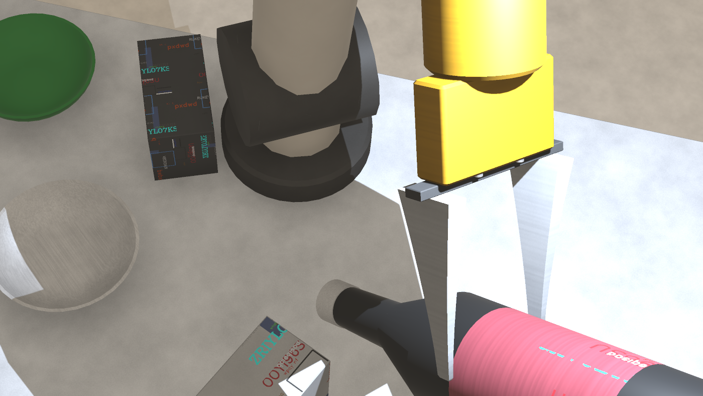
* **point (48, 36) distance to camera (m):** 1.27
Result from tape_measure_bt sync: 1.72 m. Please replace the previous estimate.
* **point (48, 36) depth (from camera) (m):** 1.72
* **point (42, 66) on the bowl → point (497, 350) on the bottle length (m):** 0.94
